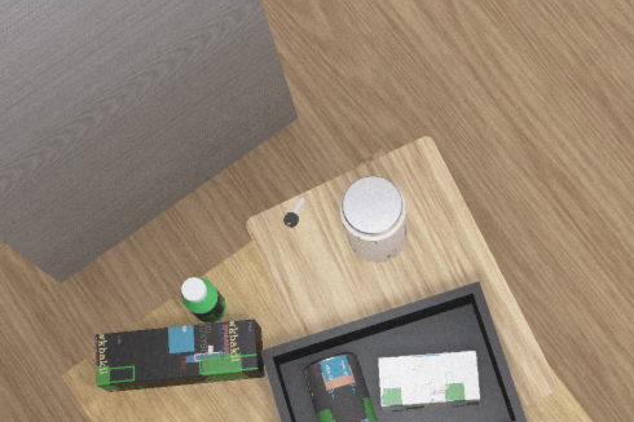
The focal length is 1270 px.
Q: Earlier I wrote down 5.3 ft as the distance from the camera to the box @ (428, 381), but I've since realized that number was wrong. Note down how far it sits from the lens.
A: Estimated at 5.4 ft.
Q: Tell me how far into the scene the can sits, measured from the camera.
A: Roughly 5.3 ft.
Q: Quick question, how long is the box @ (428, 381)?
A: Probably 0.4 ft.
